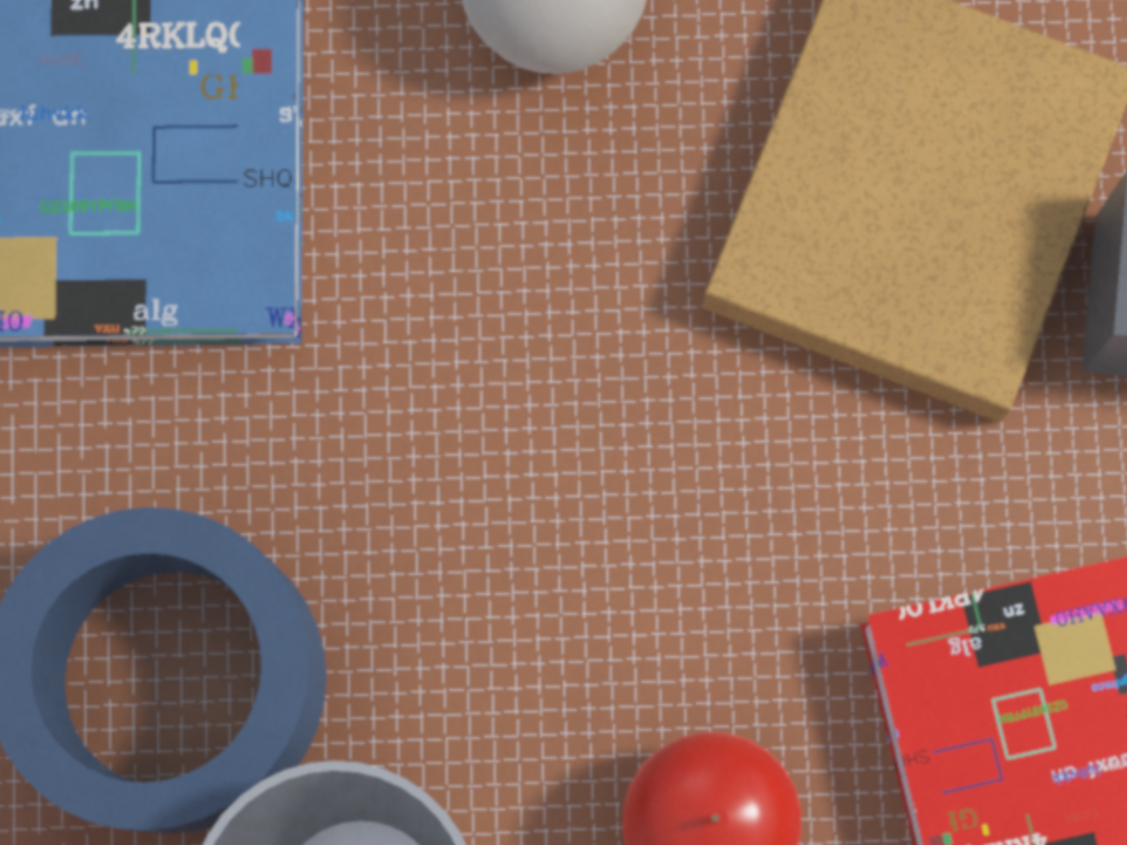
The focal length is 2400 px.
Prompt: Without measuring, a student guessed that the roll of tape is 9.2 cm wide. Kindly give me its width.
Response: ~10.8 cm.

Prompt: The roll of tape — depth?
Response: ~80.9 cm.

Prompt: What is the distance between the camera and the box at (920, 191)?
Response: ~83.9 cm.

